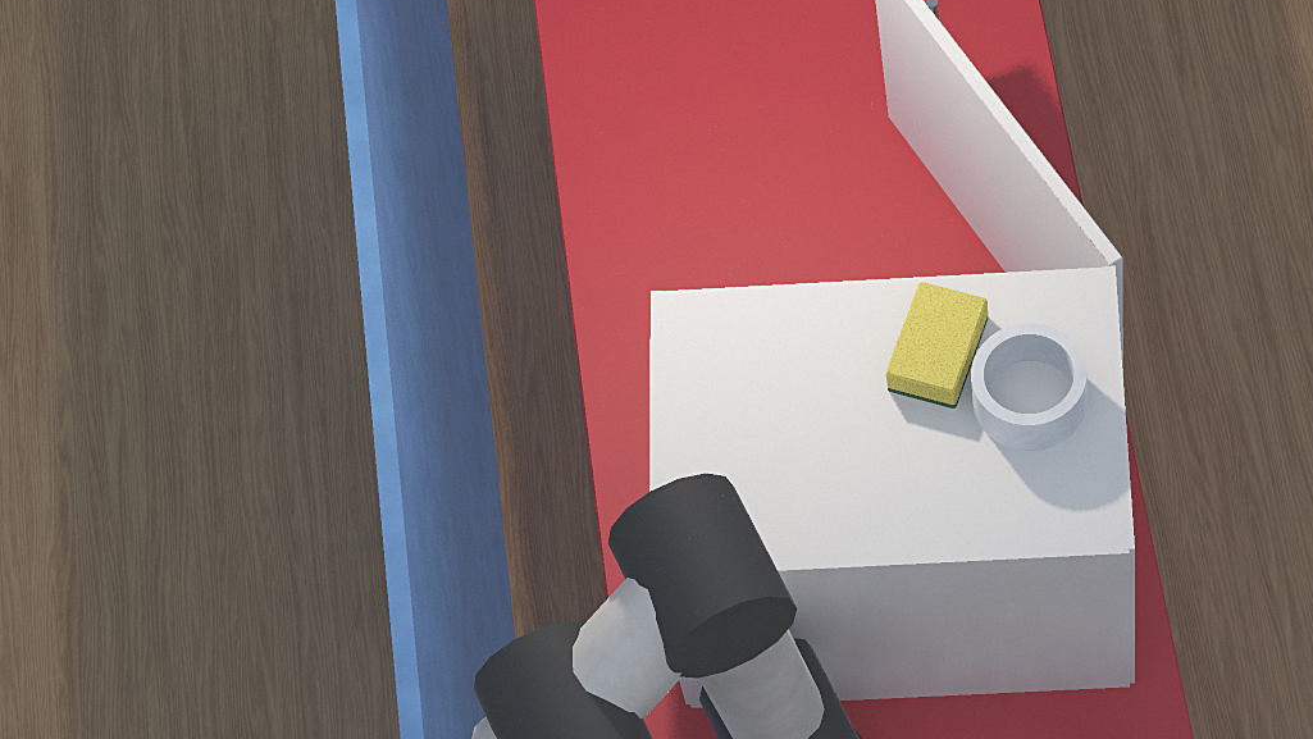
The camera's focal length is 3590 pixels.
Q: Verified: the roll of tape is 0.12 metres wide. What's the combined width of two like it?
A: 0.24 metres
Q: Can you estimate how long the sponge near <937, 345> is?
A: 0.13 metres
